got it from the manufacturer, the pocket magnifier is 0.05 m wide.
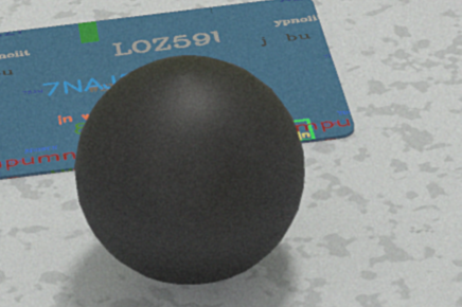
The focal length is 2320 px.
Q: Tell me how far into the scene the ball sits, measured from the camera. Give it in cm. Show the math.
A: Physical size ≈ 3.9 cm
Opposite edges: (74, 169), (304, 169)
Apparent size = 304 - 74 = 230 px
Depth = focal length × physical size / apparent size = 2320 × 3.9 / 230 = 39.3 cm
